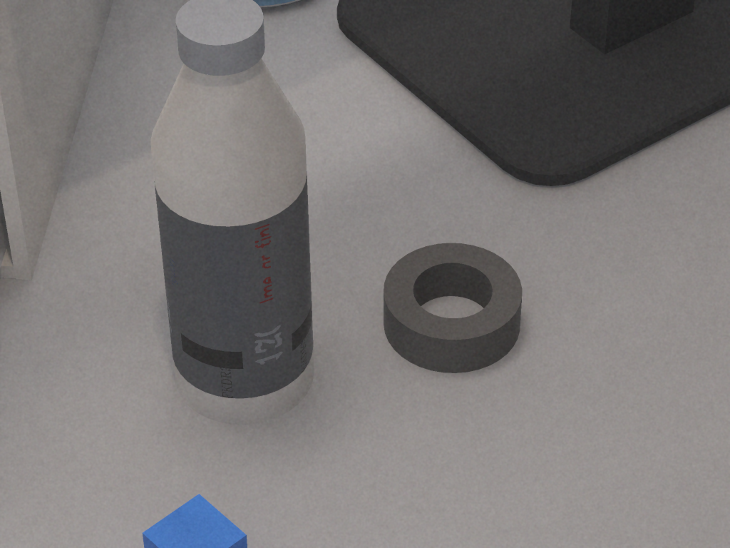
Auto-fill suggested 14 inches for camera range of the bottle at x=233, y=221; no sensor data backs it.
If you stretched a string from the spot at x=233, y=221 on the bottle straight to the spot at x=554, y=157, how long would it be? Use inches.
Straight line: 8.6 inches.
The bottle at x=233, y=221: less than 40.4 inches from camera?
Yes
